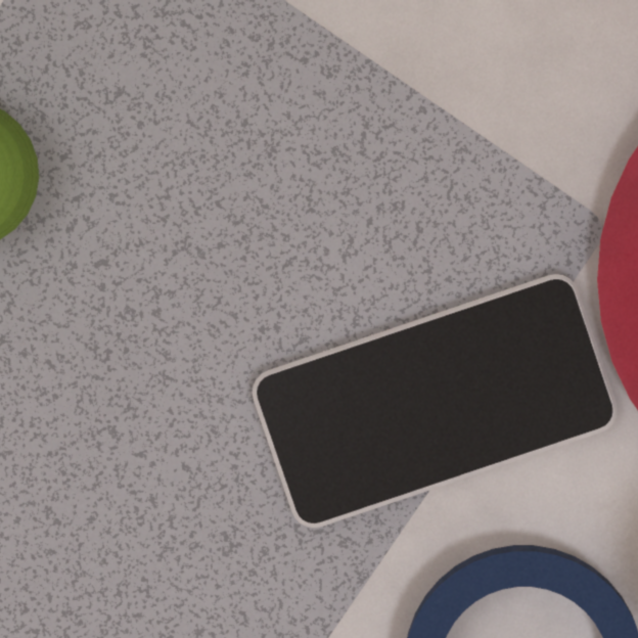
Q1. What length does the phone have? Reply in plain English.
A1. around 0.15 m

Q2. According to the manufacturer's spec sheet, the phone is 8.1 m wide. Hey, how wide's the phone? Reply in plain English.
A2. That 8.1 m doesn't fit this picture. I'd estimate 0.07 m.

